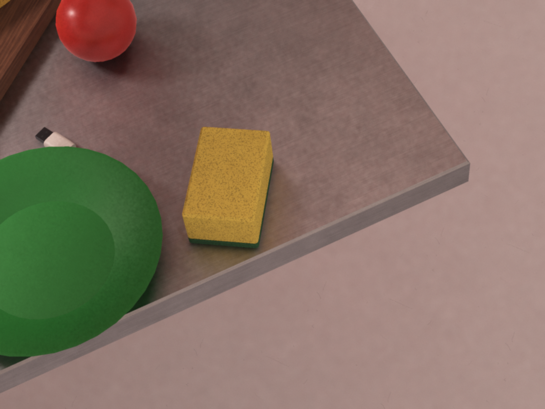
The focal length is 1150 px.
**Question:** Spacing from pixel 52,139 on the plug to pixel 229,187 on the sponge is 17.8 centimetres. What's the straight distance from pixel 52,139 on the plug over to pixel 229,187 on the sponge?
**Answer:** 17.8 centimetres

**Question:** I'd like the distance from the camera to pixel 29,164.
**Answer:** 94.9 centimetres

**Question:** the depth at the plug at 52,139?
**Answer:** 97.5 centimetres

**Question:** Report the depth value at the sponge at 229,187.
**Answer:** 89.3 centimetres

